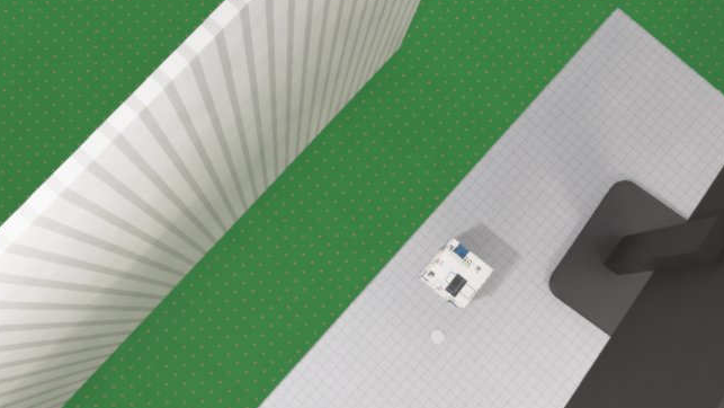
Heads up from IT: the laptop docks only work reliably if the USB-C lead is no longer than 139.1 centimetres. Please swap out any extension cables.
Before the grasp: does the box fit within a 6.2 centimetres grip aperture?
No.
